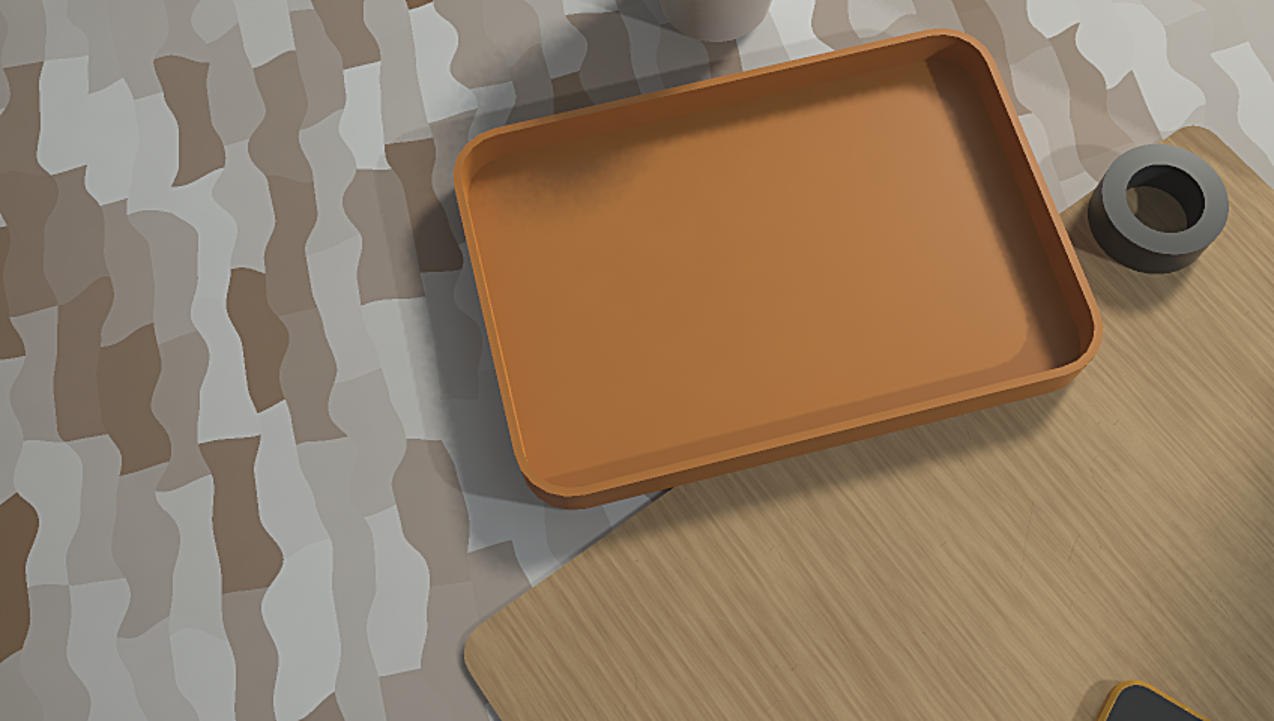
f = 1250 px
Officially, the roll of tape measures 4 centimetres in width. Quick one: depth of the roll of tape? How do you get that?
Physical size = 4.0 cm, as given
Edges: (1104, 174), (1209, 244)
Size in the image = sqrt((1209 - 1104)^2 + (244 - 174)^2) = 126 px
Depth = focal length * physical size / size in the image = 1250 * 4.0 / 126 = 39.7 cm
